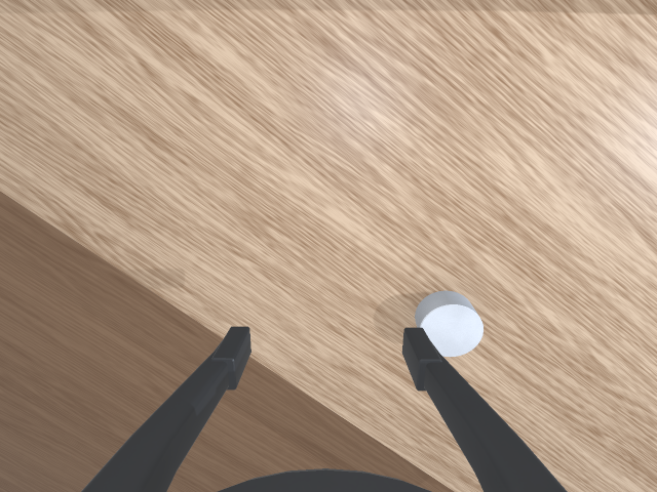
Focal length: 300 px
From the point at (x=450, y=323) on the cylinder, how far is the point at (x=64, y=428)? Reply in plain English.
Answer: In the real scene, the point at (x=450, y=323) on the cylinder and the point at (x=64, y=428) are separated by 180.8 centimetres, point to point.
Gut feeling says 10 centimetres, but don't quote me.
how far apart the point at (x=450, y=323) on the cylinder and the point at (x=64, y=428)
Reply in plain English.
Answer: A straight line from the point at (x=450, y=323) on the cylinder to the point at (x=64, y=428) would be 180.8 centimetres long.
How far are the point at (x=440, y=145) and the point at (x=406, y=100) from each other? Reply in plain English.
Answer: The vector from the point at (x=440, y=145) to the point at (x=406, y=100) has a length of 4.2 centimetres.
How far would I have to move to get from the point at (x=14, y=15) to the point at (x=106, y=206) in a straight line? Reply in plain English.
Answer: The point at (x=14, y=15) and the point at (x=106, y=206) are 15.1 centimetres apart.
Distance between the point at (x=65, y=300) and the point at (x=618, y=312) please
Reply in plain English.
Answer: The segment joining the point at (x=65, y=300) and the point at (x=618, y=312) has a length of 146.1 centimetres.
